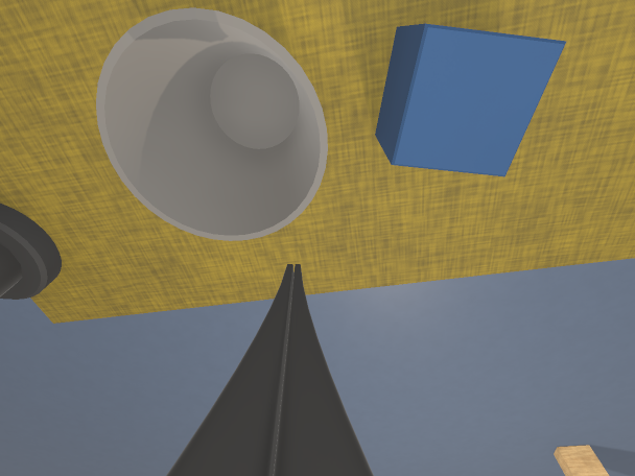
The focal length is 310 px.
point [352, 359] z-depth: 1463 mm
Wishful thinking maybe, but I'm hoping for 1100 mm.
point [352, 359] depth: 1463 mm
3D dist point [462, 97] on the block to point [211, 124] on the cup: 143 mm
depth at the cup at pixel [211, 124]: 197 mm
